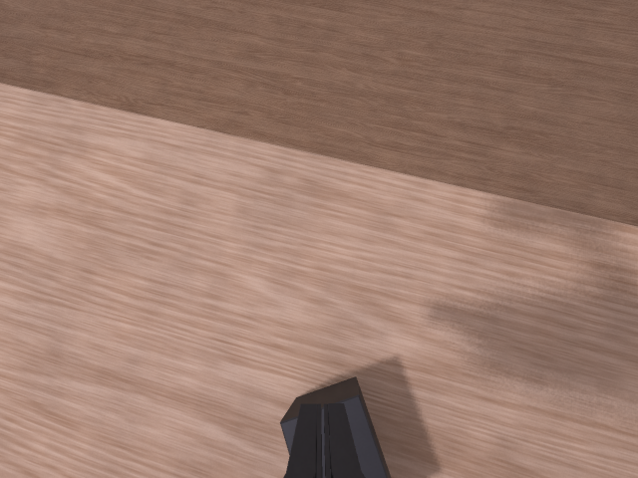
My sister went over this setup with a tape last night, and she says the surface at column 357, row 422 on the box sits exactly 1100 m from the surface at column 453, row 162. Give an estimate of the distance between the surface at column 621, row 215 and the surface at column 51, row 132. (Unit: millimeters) 1309 mm
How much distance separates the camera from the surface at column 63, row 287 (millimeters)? The surface at column 63, row 287 sits about 277 mm away.
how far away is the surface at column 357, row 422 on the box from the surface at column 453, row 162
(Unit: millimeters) I think there's been a mix-up: it looks like 1061 mm, not 1100 m.
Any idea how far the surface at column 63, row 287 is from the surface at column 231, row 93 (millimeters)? It comes to 1086 mm.
